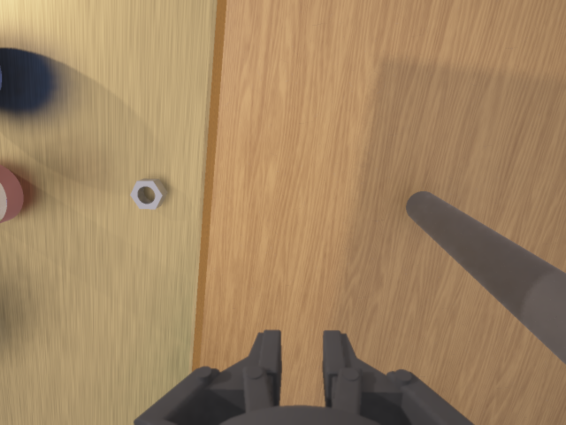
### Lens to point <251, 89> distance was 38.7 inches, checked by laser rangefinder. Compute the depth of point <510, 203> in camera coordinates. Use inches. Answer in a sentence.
Point <510, 203> has a depth from the camera of 40.1 inches.

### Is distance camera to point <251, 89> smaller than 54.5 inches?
yes

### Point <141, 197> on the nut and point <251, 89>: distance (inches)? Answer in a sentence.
The segment joining point <141, 197> on the nut and point <251, 89> has a length of 31.5 inches.

